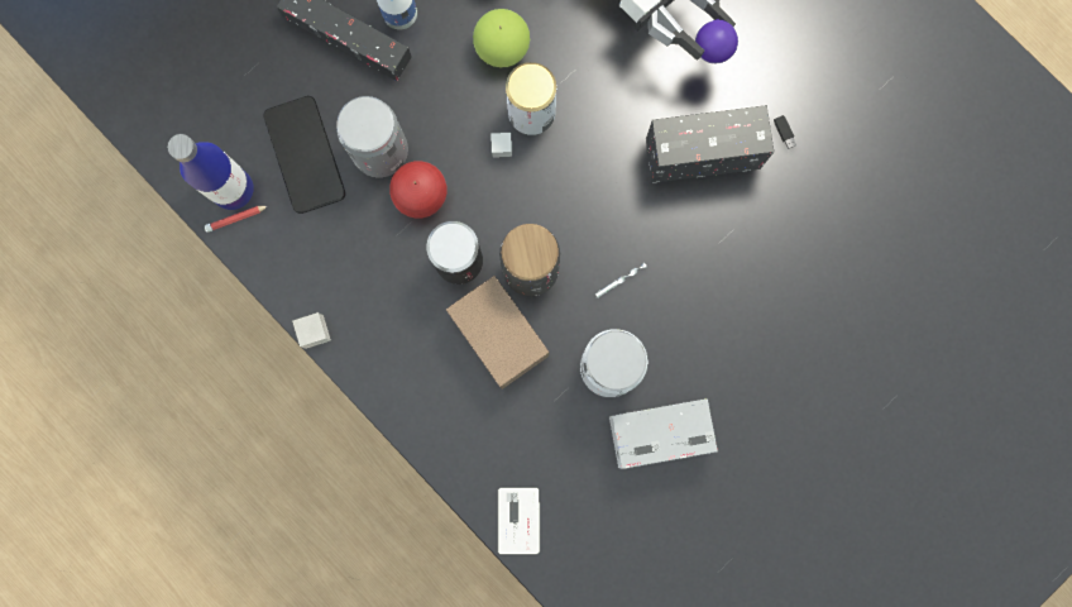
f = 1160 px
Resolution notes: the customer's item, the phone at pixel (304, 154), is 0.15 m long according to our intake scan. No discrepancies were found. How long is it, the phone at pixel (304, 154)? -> 0.15 m
